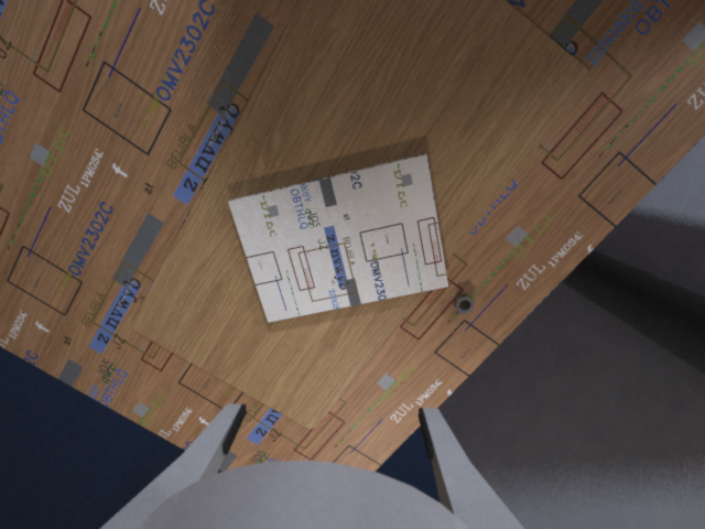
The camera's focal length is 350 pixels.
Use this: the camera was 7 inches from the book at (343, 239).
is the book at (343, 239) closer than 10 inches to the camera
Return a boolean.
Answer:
true
